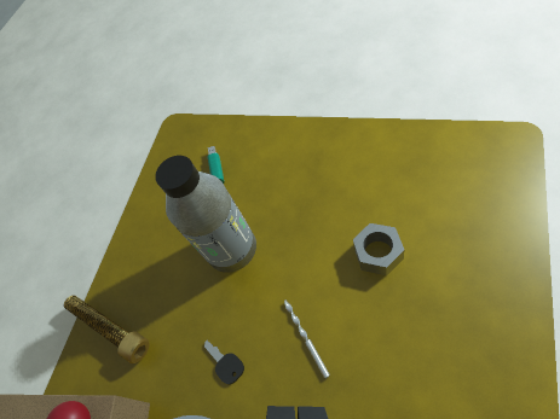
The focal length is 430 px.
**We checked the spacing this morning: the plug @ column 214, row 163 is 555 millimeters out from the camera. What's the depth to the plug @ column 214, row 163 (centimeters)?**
55.5 cm

